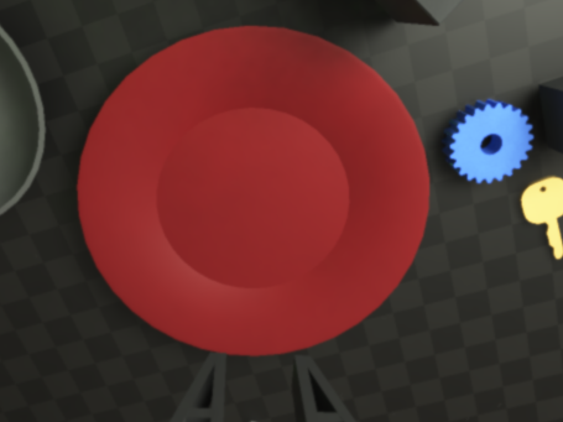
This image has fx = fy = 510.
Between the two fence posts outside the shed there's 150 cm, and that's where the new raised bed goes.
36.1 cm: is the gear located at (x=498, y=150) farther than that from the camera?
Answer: nope
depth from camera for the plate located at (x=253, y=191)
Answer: Somewhere near 31.2 cm.
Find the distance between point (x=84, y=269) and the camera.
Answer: I'd estimate 32.9 cm.
